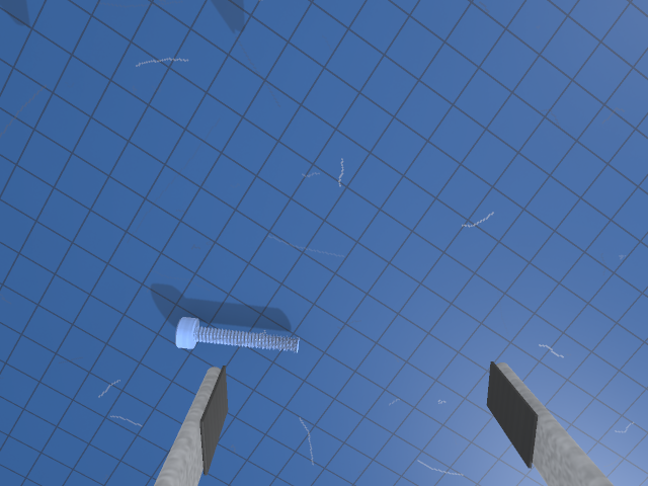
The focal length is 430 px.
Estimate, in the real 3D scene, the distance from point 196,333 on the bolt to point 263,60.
10.1 centimeters.
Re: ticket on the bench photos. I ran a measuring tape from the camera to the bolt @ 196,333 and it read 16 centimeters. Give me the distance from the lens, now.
16 centimeters.
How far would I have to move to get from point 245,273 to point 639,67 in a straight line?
15.6 centimeters.
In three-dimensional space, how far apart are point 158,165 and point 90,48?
4.4 centimeters.
